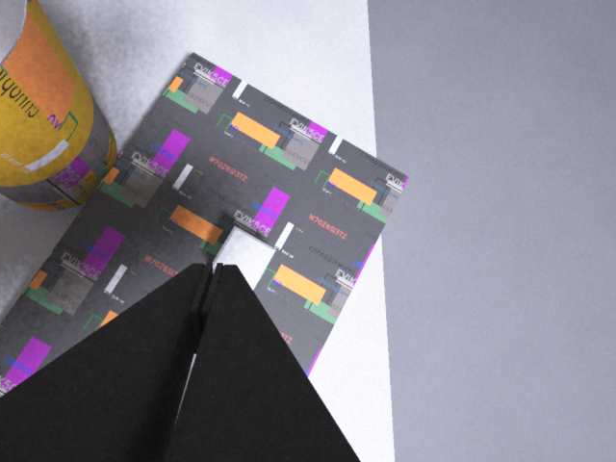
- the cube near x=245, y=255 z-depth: 19.4 cm
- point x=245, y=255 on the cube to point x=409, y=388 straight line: 12.2 cm
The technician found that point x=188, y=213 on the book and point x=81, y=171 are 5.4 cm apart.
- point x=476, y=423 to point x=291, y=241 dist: 14.5 cm
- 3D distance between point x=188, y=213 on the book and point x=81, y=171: 5.4 cm
